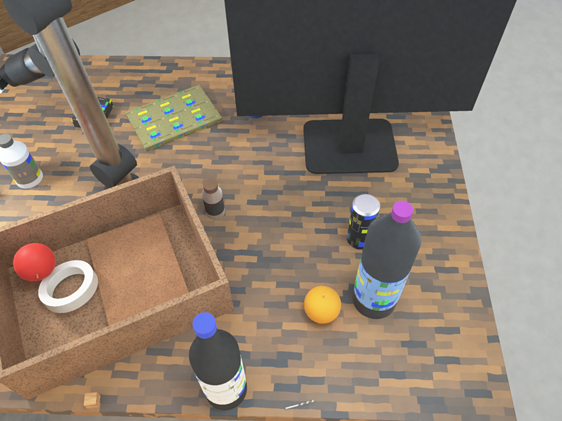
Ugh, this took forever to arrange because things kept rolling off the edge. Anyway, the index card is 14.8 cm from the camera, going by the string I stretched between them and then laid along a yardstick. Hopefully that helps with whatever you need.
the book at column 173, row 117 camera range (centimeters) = 130.4
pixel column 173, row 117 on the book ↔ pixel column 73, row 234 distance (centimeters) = 39.7
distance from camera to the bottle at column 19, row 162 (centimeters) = 113
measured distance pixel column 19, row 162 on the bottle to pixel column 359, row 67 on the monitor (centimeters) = 75.8
